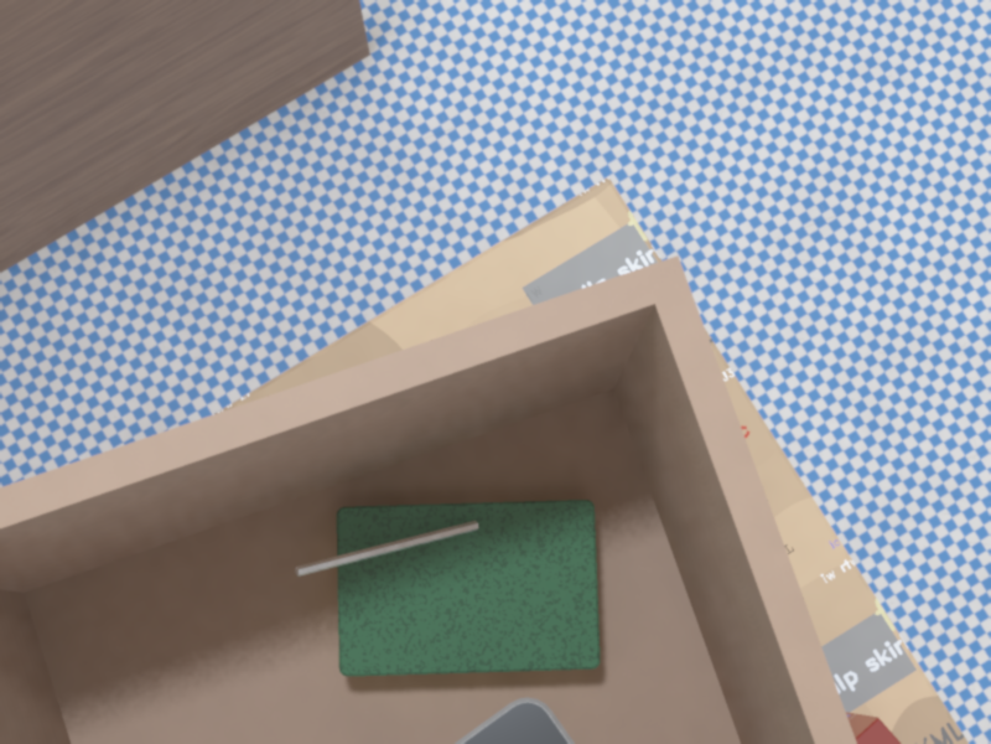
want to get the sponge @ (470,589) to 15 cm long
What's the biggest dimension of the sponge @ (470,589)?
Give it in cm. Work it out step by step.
Depth ≈ 84.1 cm
Endpoints: (338, 591), (597, 584)
Size in the image = √((597 - 338)² + (591 - 584)²) = 259 px
Focal length ≈ 1980 px
Real size = depth · size in the image / focal length = 84.1 · 259 / 1980 = 11.0 cm
